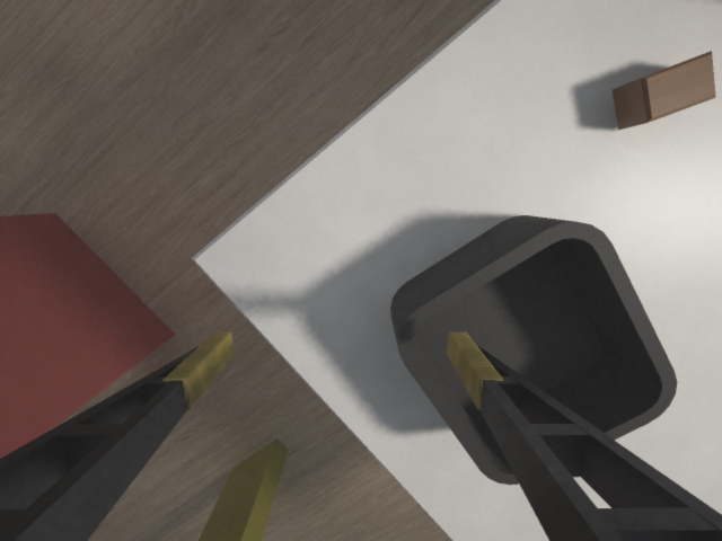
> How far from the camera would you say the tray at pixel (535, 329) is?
0.159 m
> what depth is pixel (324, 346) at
0.166 m
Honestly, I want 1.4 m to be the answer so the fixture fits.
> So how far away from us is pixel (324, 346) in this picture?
0.166 m
